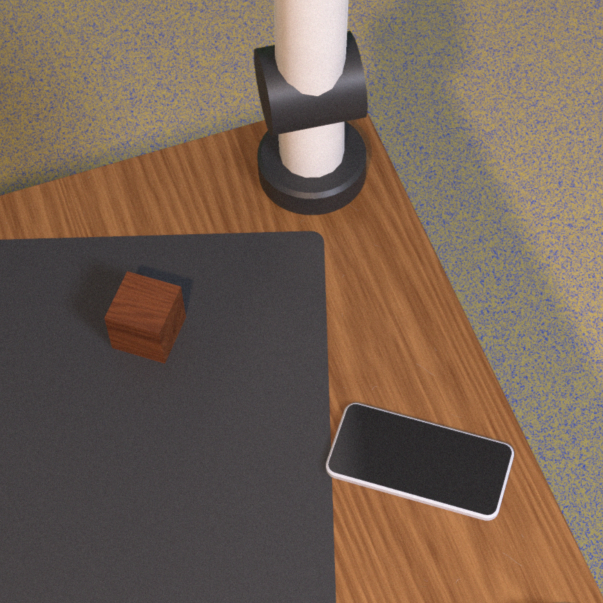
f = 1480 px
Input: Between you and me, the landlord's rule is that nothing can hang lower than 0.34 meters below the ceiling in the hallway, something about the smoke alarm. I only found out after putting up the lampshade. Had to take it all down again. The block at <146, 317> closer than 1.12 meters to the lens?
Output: no
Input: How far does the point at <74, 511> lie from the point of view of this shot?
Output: 1.28 meters
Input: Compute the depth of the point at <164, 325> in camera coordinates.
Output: 1.32 meters
